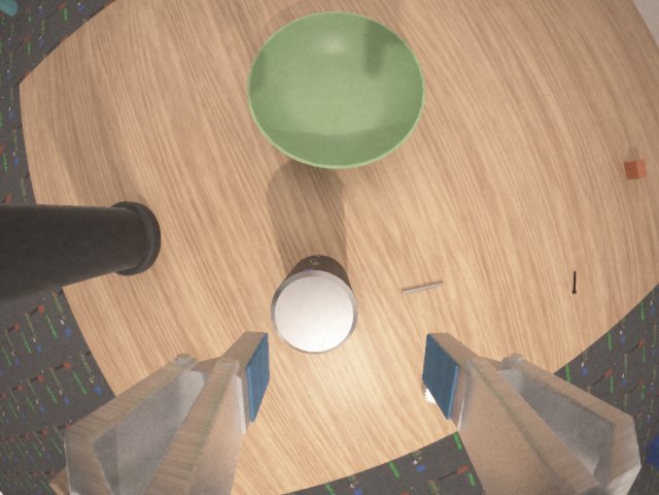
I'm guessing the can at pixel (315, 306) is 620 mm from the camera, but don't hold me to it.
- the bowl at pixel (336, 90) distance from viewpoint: 335 mm
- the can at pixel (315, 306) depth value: 233 mm
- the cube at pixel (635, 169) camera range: 322 mm
